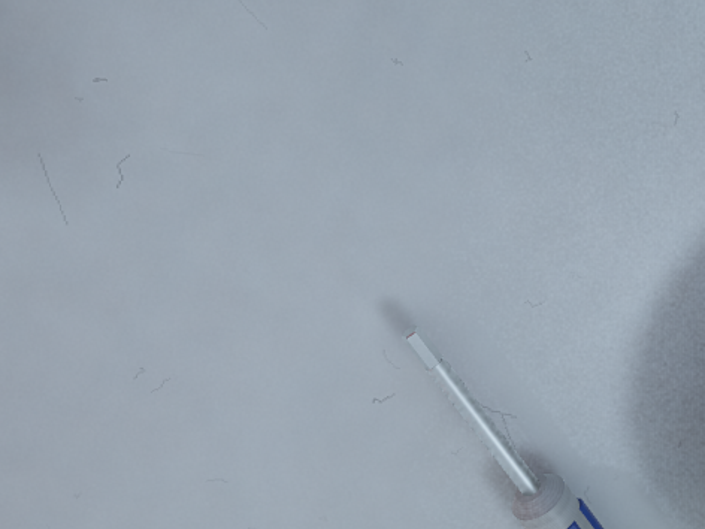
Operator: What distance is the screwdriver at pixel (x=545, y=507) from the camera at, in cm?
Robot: 20.7 cm.
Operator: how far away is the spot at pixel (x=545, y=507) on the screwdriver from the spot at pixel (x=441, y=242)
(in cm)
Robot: 7 cm.
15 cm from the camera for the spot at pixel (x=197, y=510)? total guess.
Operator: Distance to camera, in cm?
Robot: 22.6 cm.
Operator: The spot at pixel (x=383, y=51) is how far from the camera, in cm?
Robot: 18.8 cm.
